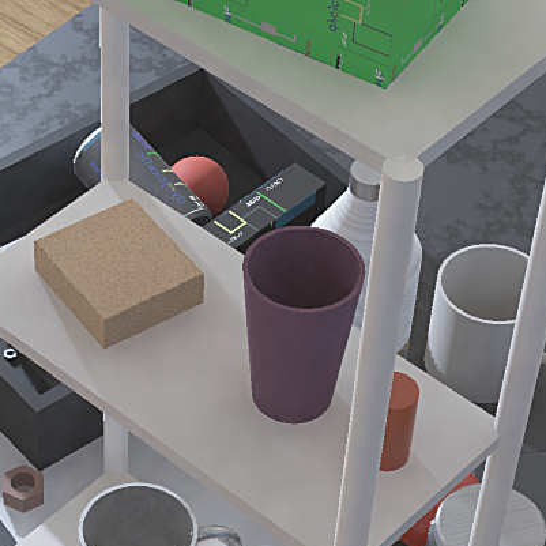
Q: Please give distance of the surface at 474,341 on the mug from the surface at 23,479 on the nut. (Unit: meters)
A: 0.38 m
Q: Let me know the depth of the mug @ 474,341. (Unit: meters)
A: 1.67 m
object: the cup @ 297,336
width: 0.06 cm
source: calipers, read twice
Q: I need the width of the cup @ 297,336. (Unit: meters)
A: I think there's been a mix-up: it looks like 0.06 m, not 0.06 cm.
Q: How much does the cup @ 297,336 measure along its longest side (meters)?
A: 0.12 m
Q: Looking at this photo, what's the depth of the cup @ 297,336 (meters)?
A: 1.21 m
